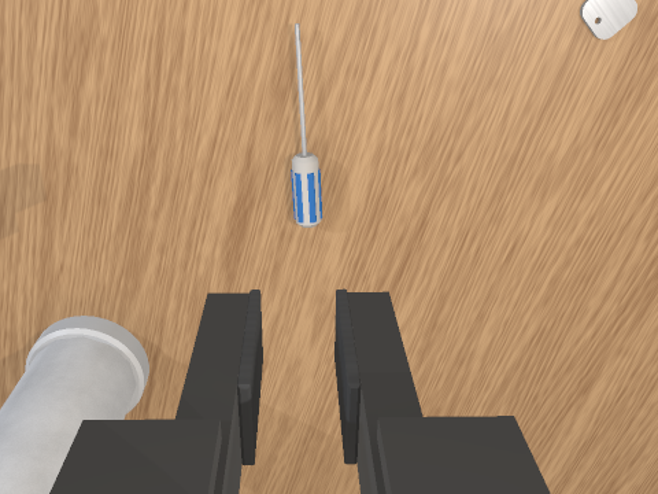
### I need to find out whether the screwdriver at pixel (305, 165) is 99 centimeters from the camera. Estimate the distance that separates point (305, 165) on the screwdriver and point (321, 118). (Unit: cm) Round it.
About 3 centimeters

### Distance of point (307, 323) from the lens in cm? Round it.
About 46 centimeters

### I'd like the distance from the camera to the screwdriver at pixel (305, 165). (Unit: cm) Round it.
About 39 centimeters

